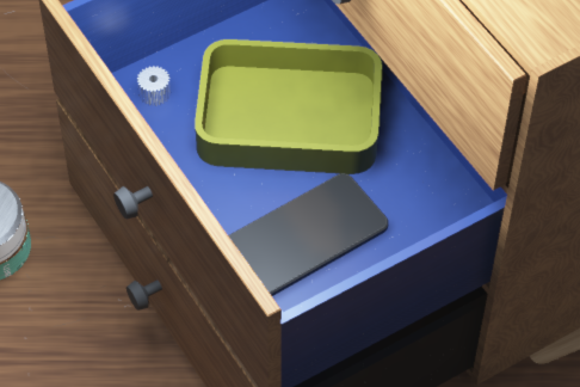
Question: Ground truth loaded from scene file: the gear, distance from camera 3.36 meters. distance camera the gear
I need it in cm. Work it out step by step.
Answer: Distance from the camera ~ 336.0 cm (from the question)
Answer: 336.0 cm
